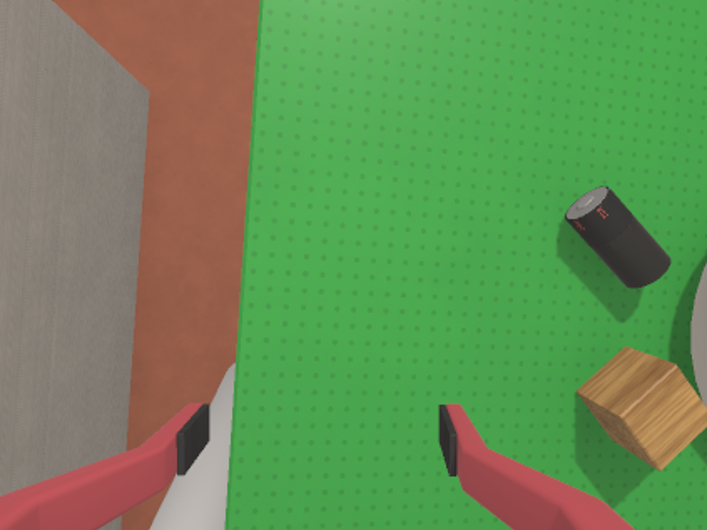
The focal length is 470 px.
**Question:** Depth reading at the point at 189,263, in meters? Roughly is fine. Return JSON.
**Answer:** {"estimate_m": 1.03}

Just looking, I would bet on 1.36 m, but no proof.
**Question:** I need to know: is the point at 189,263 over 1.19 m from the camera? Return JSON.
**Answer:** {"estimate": false}

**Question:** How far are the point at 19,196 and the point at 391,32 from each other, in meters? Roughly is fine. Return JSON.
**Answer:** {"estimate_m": 0.54}

